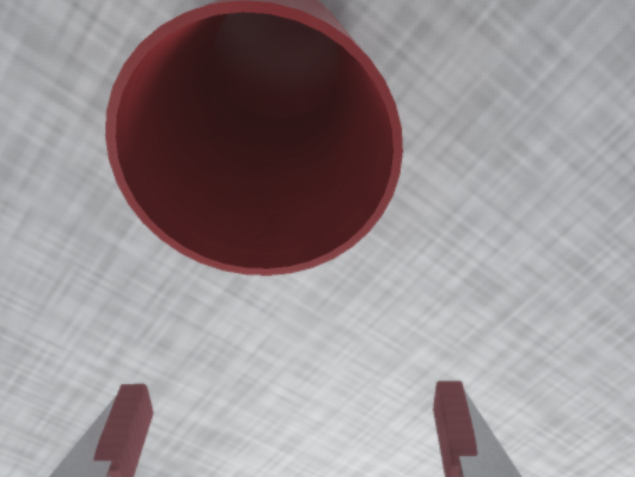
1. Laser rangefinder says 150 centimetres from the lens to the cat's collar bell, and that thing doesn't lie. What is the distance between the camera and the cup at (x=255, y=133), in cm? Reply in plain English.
Looks like 28 centimetres.
